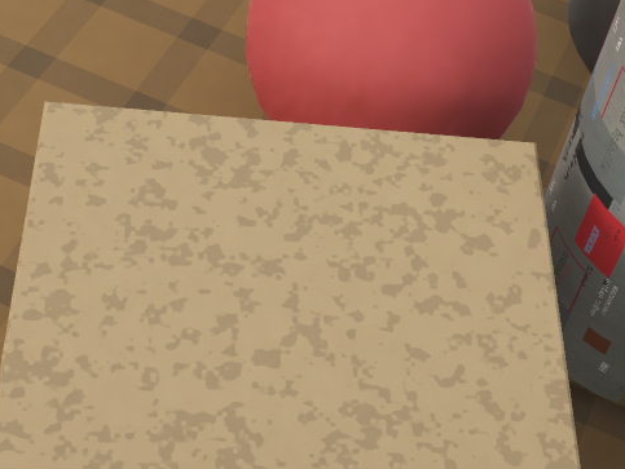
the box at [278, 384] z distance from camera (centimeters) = 24.8
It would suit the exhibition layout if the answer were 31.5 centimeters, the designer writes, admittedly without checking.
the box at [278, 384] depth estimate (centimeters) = 24.8
